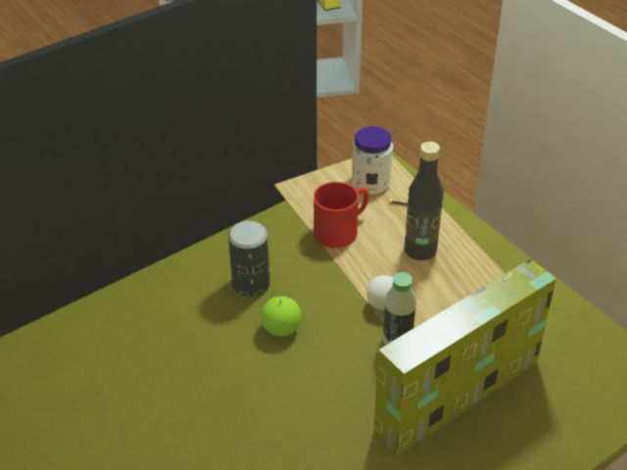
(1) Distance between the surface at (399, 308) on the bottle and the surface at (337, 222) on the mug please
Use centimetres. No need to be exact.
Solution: 26
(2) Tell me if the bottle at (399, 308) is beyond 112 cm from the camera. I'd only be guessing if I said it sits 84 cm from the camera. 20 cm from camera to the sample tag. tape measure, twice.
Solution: Yes.
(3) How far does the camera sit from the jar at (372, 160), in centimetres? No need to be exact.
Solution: 185
